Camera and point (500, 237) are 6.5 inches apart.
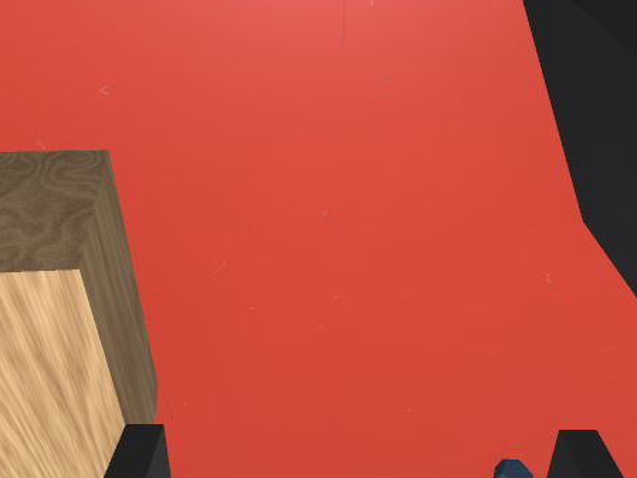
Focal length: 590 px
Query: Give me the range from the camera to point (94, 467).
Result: 5.8 inches.
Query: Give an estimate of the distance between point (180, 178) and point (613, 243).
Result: 4.1 inches.
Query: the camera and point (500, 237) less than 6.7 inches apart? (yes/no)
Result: Yes.
